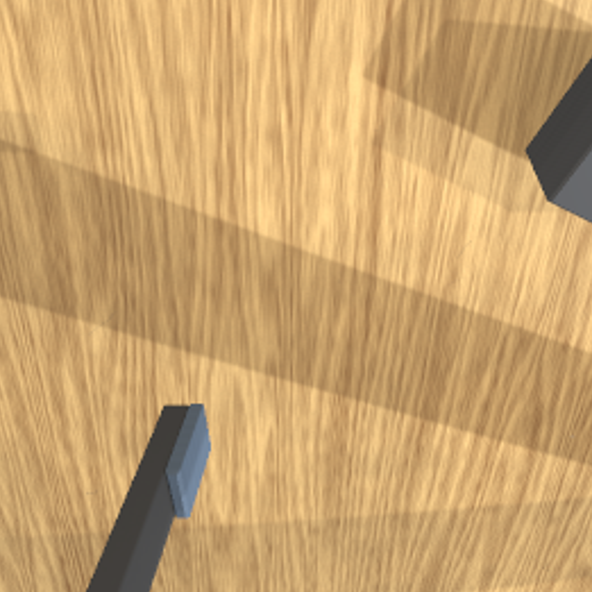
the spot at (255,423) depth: 27.9 cm
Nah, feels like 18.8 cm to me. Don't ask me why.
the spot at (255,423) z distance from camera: 27.9 cm
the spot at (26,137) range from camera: 20.8 cm
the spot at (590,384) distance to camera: 25.1 cm
